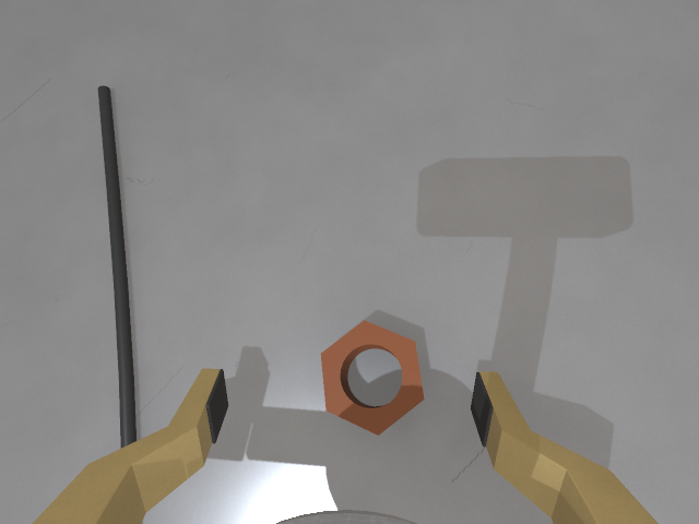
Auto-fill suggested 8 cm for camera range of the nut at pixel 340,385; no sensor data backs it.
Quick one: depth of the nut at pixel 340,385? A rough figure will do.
Its depth is about 15 cm.
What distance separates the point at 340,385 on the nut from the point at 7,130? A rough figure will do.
21 cm
